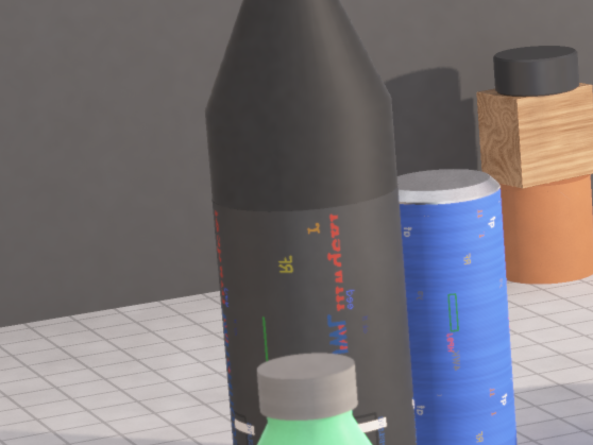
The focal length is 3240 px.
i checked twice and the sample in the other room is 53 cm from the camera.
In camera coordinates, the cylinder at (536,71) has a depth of 174 cm.
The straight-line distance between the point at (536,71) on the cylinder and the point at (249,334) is 48 cm.
